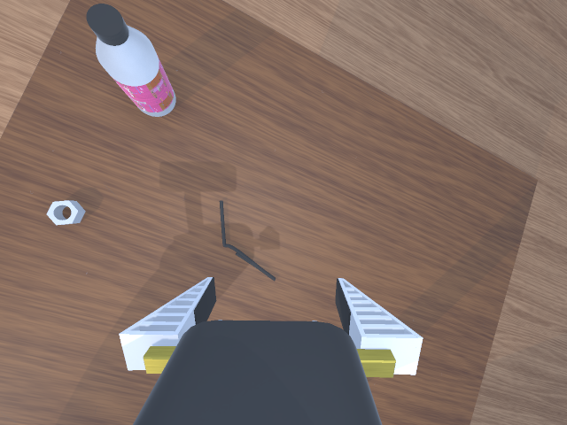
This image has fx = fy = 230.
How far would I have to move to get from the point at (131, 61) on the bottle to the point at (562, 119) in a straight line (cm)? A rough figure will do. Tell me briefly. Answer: Around 236 centimeters, point to point.
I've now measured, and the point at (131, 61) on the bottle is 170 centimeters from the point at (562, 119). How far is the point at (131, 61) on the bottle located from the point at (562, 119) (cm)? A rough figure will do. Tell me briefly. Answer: Based on your figure, 170 centimeters.
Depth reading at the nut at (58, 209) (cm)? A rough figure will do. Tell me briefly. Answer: It's 23 centimeters away.
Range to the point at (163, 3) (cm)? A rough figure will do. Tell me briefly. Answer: It's 26 centimeters away.
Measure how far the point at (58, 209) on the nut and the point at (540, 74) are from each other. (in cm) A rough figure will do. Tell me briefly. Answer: It comes to 172 centimeters.
